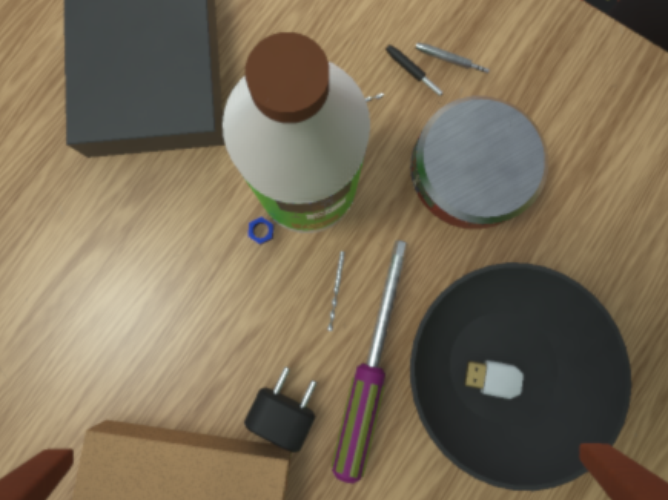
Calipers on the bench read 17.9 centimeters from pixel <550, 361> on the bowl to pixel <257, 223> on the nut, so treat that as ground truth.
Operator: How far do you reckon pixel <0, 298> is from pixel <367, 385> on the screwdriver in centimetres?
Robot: 21.1
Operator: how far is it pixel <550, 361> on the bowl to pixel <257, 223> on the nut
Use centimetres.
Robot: 17.9
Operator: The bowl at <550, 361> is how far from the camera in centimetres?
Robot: 31.9
